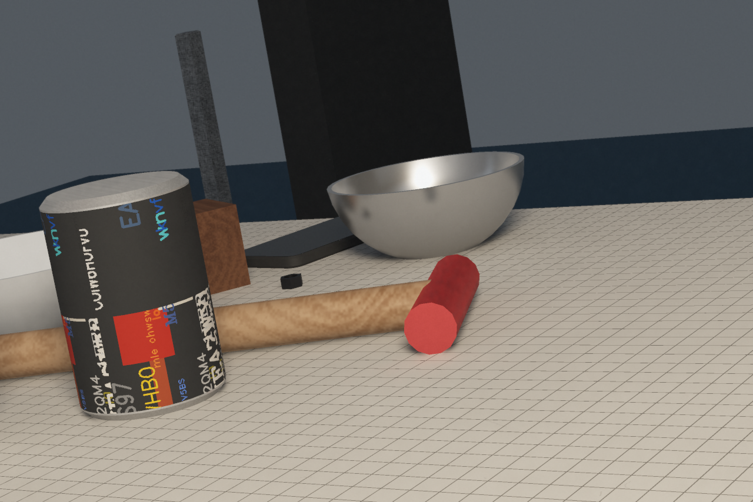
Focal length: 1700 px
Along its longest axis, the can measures 12 cm.
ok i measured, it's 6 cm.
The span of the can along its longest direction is 6 cm.
